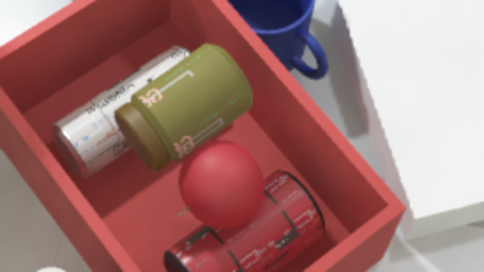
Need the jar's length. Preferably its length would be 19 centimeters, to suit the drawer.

About 10.2 centimeters, I think.

